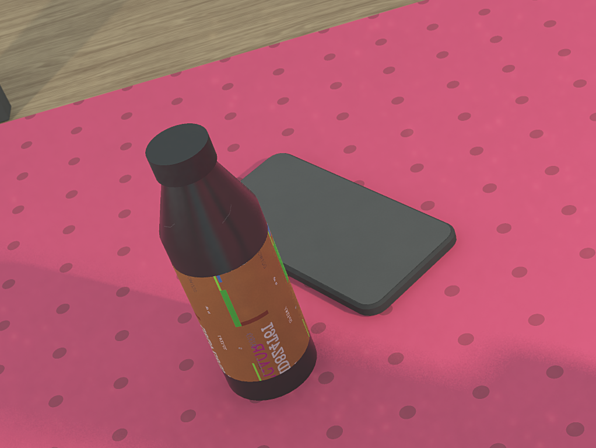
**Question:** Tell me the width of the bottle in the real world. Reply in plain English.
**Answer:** Around 0.048 m across.

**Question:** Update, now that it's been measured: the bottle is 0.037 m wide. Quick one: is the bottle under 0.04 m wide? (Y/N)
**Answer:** Y

